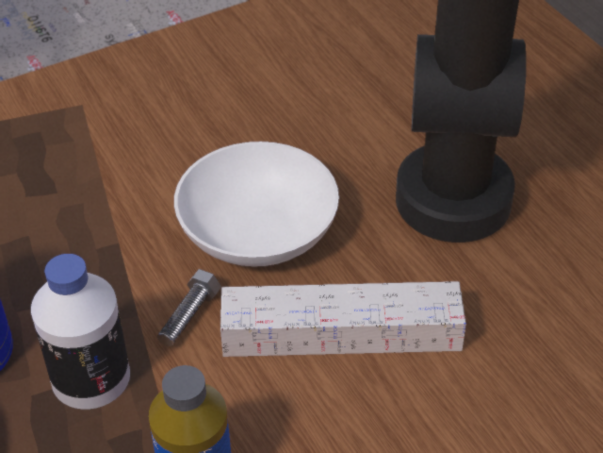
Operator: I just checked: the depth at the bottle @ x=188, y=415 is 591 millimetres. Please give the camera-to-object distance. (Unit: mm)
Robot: 591
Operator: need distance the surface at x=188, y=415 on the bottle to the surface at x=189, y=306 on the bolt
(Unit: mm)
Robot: 139
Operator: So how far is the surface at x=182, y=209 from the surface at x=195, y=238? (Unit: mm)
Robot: 38
